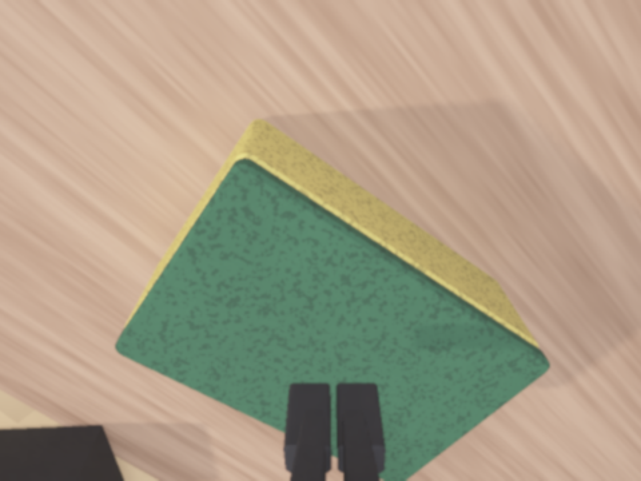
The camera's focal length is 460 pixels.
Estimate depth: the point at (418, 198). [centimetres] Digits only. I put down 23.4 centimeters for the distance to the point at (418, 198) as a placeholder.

14.4

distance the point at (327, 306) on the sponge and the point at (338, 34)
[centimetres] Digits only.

7

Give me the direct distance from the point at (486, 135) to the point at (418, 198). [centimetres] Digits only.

2.6

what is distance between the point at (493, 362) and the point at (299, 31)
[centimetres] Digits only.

10

